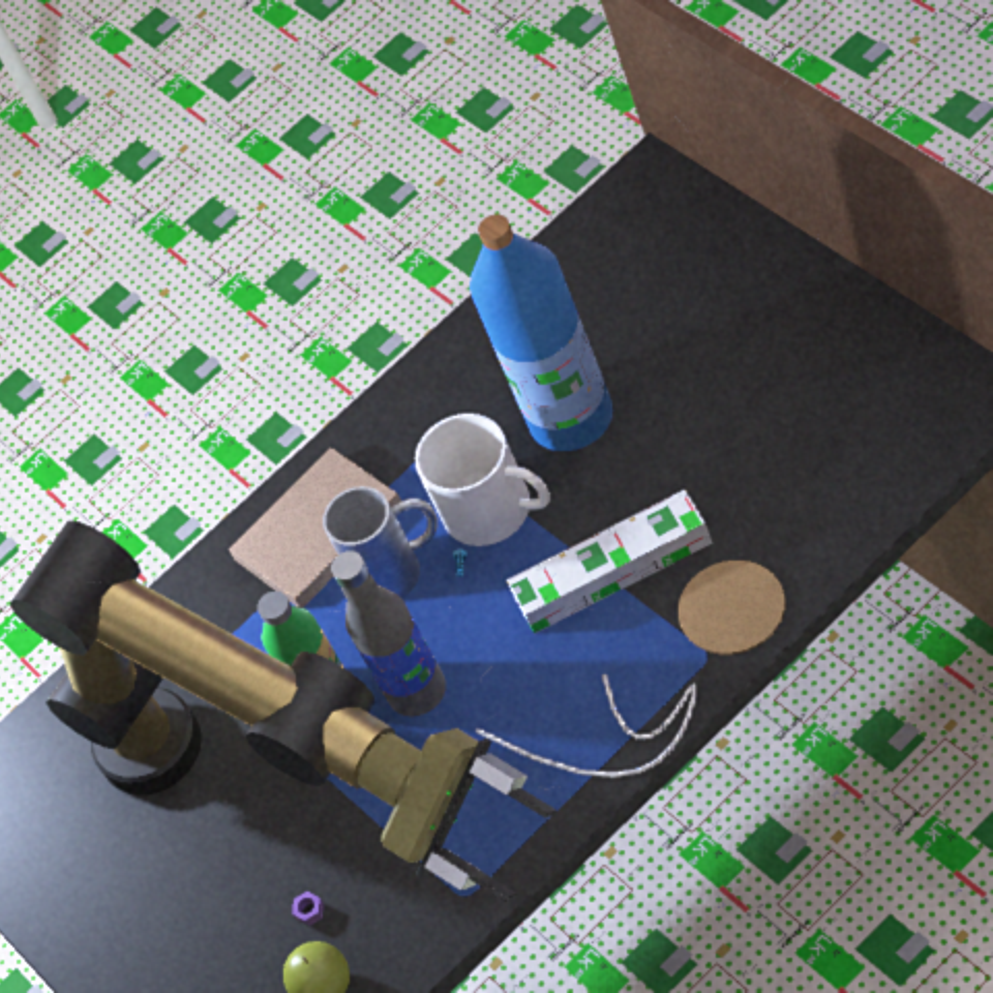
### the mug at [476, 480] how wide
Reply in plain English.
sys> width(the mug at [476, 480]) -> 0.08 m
Measured across, the mug at [476, 480] comes to 0.08 m.

